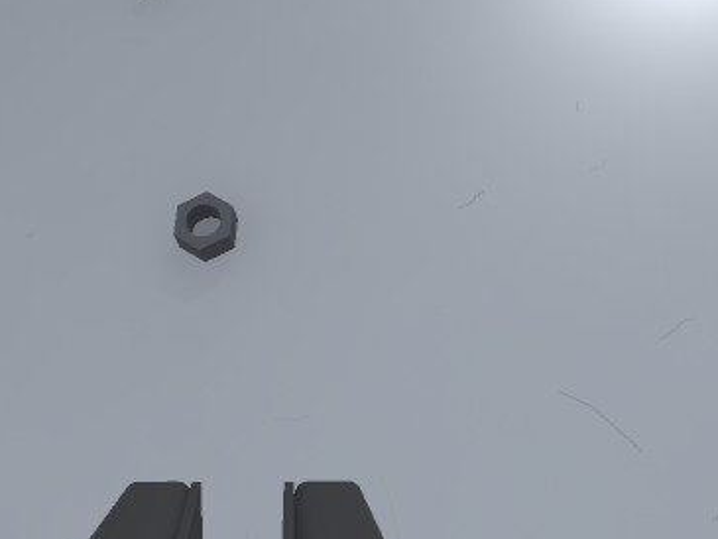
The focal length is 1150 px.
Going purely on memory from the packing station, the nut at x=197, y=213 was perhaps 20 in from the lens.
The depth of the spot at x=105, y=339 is 12 in.
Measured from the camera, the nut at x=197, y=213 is 13 in away.
